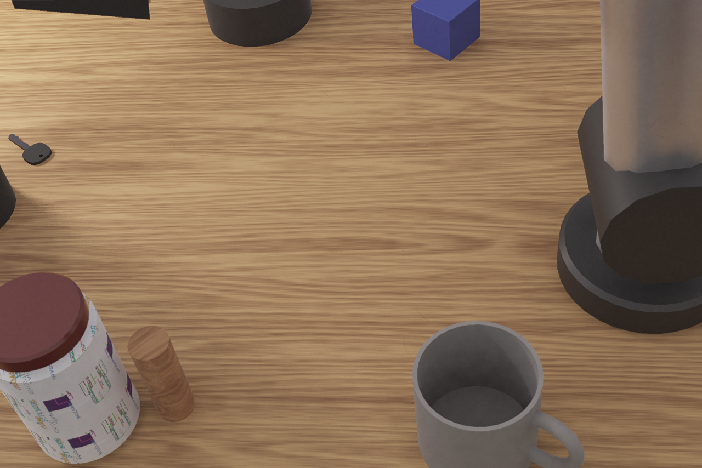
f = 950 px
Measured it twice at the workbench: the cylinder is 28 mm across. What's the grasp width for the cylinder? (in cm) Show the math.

Actual size = 2.8 cm (as stated)
Answer: 2.8 cm
